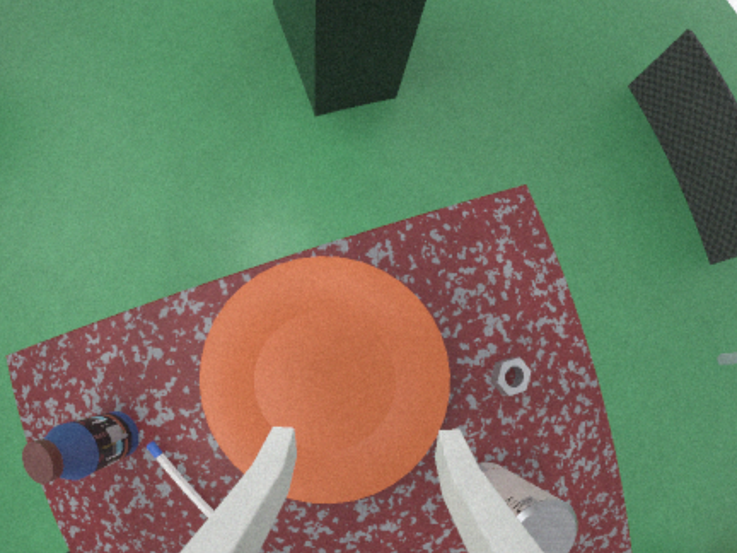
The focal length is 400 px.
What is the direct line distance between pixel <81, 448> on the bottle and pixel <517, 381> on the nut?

375 millimeters.

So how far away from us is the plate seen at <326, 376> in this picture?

336 millimeters.

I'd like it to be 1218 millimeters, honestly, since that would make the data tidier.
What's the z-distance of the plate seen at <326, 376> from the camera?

336 millimeters.

